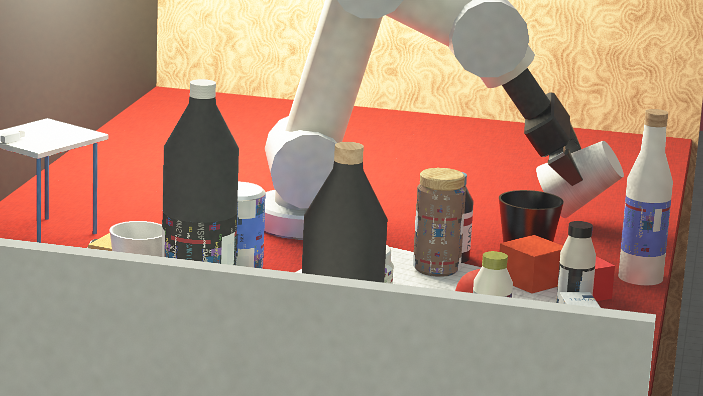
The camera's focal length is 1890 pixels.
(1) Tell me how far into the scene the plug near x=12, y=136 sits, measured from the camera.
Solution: 251 cm
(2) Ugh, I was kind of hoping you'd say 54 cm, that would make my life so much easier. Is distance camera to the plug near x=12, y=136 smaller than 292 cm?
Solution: yep
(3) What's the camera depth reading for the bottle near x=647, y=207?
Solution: 248 cm
